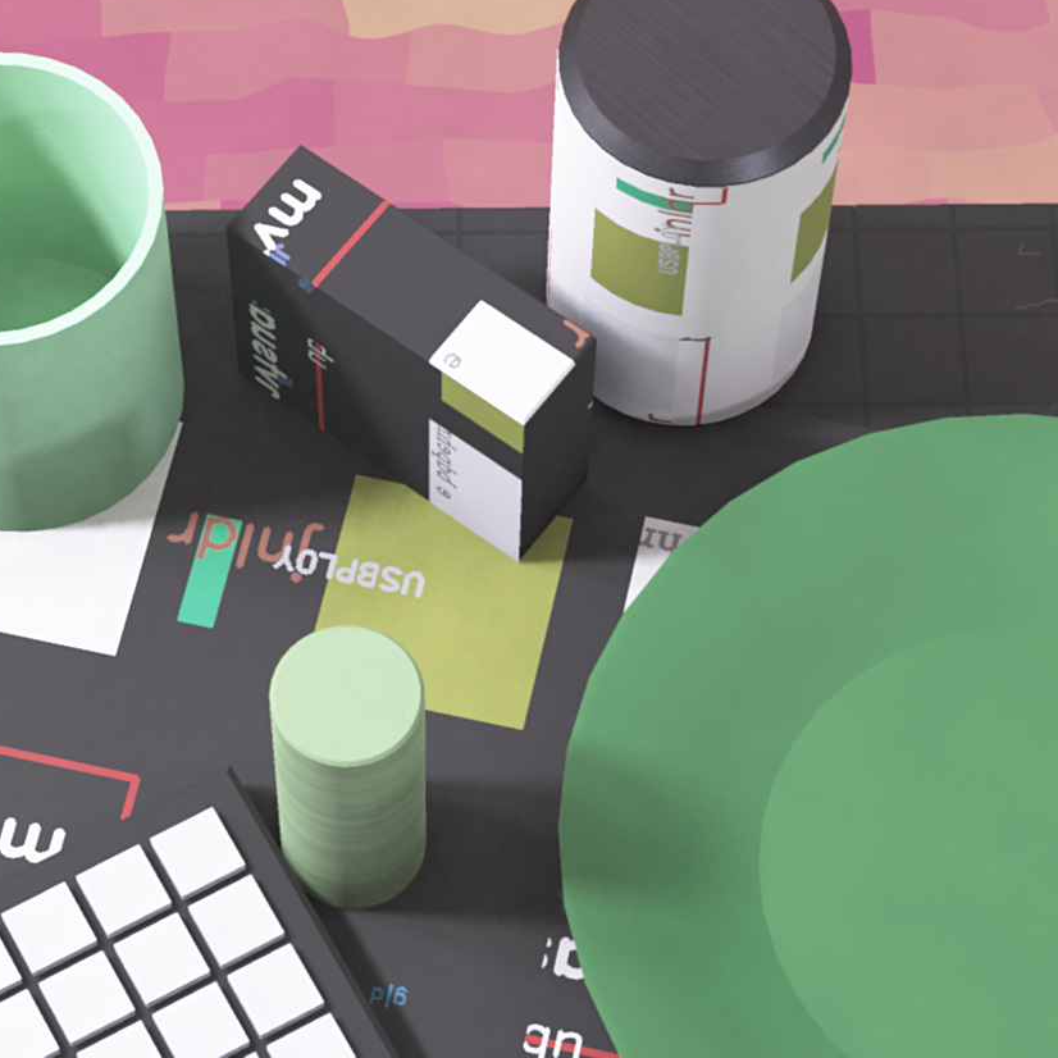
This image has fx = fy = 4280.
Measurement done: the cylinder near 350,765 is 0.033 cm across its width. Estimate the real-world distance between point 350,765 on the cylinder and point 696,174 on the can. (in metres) 0.151 m
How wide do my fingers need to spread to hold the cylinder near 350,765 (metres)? About 0.033 m, going by the photo. Is 0.033 cm a typo?
